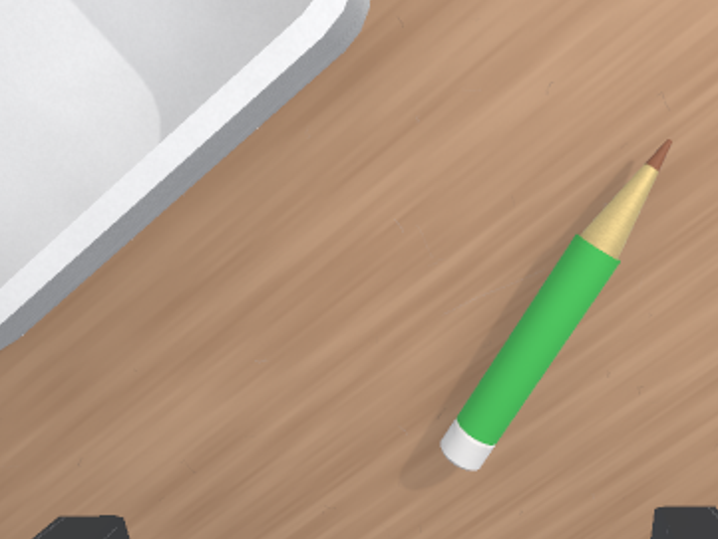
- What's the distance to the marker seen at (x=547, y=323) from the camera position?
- Around 0.145 metres
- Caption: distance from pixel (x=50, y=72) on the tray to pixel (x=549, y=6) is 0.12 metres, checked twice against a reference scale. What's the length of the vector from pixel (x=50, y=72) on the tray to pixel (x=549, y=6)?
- 0.12 metres
